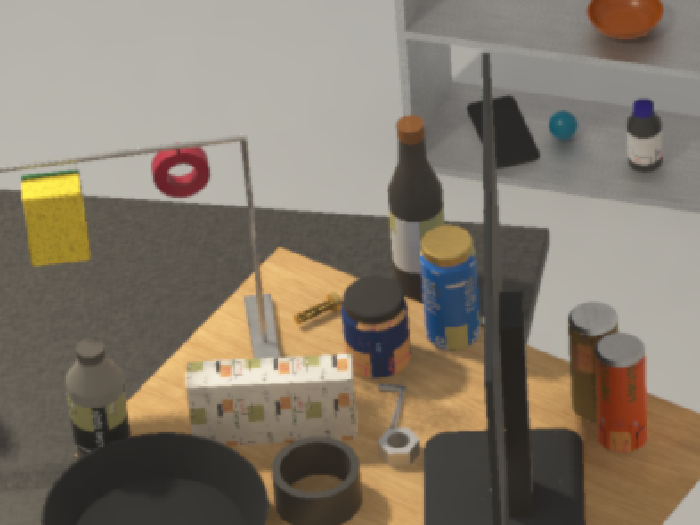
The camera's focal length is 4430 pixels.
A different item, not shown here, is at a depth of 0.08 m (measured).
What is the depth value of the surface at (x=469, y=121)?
6.55 m
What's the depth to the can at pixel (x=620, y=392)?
4.67 m
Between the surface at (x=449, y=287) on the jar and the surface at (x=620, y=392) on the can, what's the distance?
0.25 m
